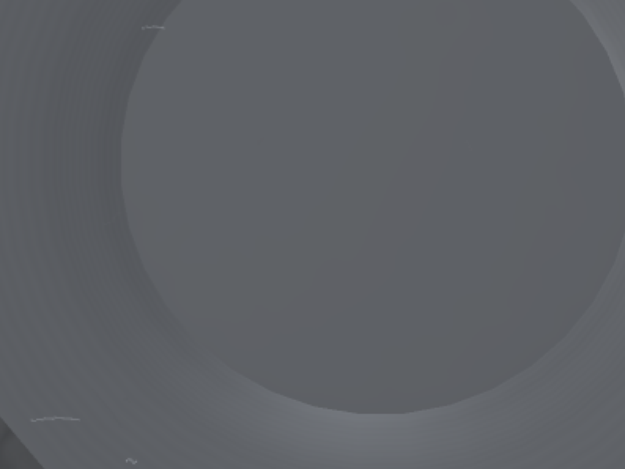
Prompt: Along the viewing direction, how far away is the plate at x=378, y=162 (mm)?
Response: 582

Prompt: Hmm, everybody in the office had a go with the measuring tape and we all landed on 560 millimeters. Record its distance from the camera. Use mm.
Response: 560

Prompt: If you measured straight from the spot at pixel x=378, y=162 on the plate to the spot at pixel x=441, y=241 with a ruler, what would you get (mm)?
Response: 19

